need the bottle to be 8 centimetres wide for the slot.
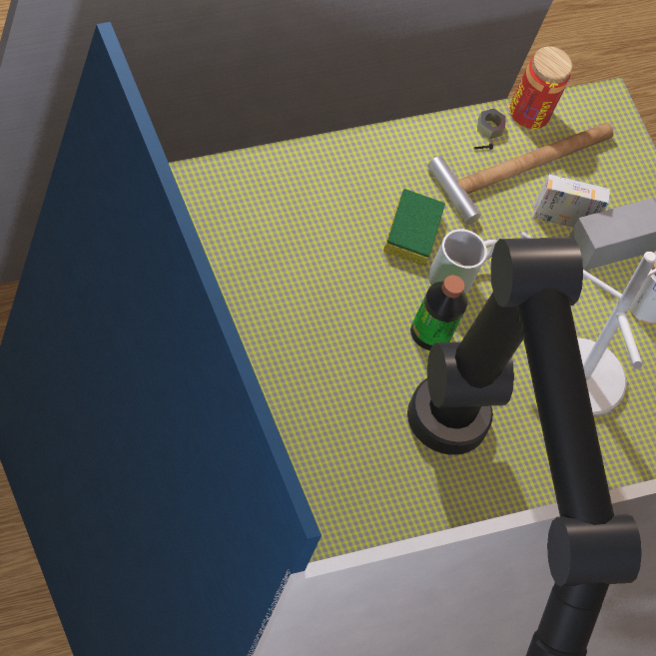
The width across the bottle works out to 6 centimetres.
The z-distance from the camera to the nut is 555 centimetres.
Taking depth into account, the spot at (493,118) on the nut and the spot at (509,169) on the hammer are 10 centimetres apart.
